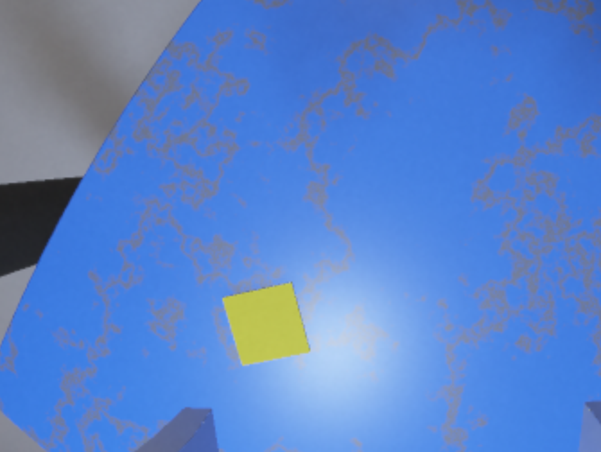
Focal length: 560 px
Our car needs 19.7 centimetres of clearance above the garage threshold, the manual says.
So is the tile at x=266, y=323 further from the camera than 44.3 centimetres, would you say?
No.
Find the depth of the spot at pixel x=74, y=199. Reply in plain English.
The z-distance from the camera to the spot at pixel x=74, y=199 is 37.1 centimetres.
